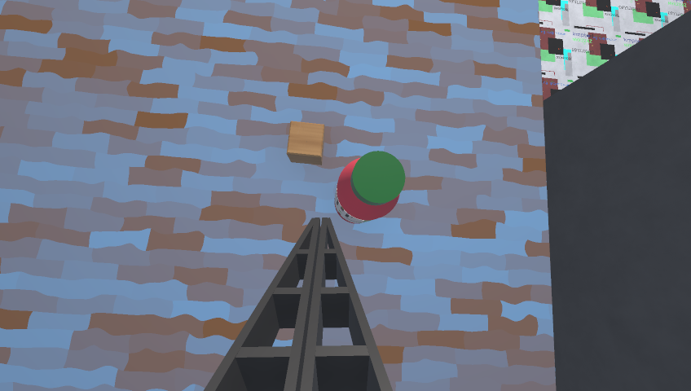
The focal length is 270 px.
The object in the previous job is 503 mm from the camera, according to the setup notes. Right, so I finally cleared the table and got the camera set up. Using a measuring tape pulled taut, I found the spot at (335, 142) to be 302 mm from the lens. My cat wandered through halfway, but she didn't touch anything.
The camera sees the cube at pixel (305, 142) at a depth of 264 mm.
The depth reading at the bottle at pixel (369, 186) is 162 mm.
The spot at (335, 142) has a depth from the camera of 302 mm.
